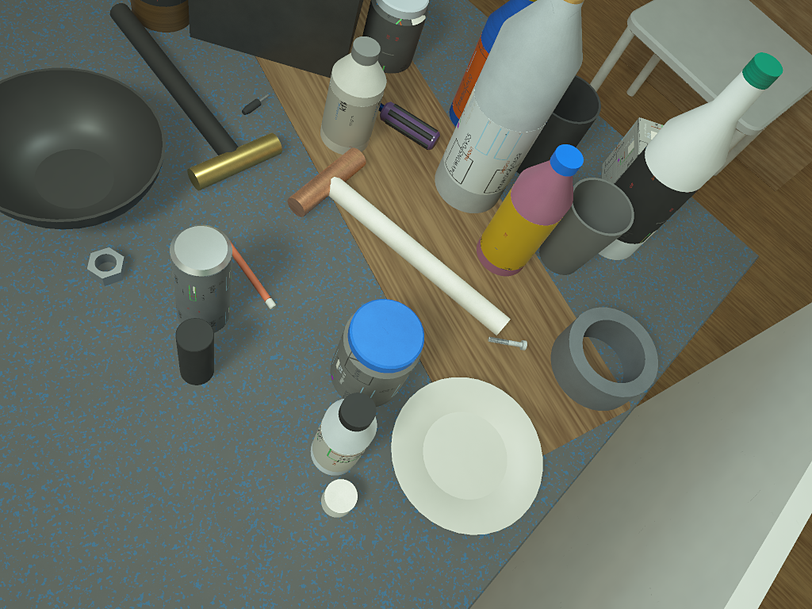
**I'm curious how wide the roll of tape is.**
11.7cm

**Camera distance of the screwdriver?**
87cm

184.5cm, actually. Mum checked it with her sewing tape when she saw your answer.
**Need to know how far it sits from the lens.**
184.5cm

